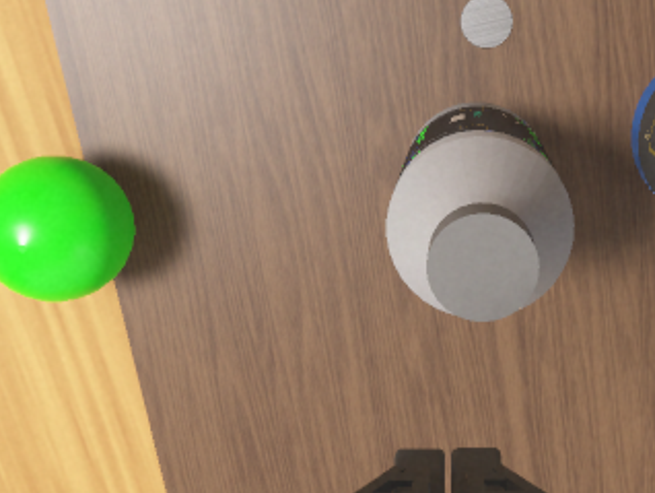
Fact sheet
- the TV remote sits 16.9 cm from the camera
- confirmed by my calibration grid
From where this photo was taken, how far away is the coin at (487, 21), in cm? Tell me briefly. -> 34.1 cm.
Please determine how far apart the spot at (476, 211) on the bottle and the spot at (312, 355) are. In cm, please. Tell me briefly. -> Roughly 17.6 cm in a straight line.
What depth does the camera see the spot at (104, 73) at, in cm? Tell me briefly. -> 37.2 cm.
